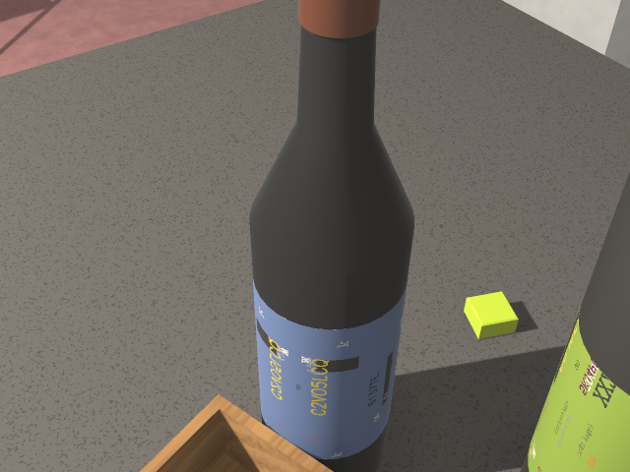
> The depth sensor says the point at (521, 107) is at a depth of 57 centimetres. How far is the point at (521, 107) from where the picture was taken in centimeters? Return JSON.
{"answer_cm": 57}
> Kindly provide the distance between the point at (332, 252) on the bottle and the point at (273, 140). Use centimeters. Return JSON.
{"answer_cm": 30.4}
